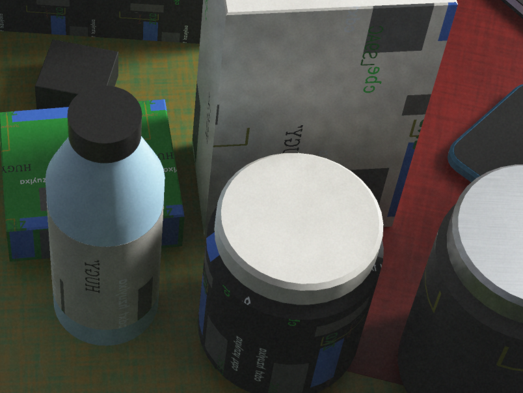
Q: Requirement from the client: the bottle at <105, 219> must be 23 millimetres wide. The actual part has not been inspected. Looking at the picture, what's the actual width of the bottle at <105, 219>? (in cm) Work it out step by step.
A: Depth ≈ 56.5 cm
Endpoints: (47, 215), (162, 215)
Apparent size = 162 − 47 = 115 px
Focal length ≈ 1320 px
Actual size = depth × apparent size / focal length = 56.5 × 115 / 1320 = 4.9 cm
